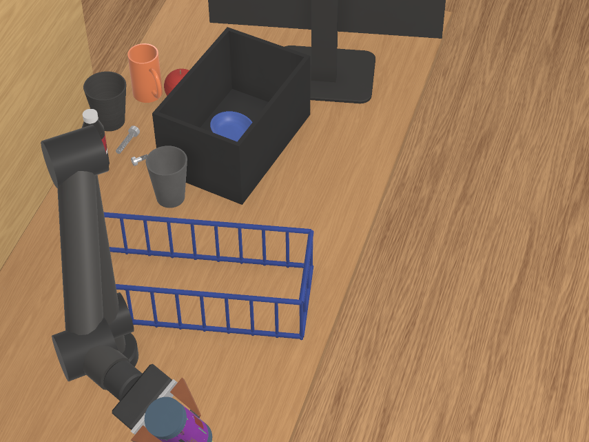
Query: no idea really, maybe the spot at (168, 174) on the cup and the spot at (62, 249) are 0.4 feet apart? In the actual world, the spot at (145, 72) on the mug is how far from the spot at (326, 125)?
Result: 1.3 feet.
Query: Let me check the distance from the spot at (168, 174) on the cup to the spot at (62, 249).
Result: 2 feet.
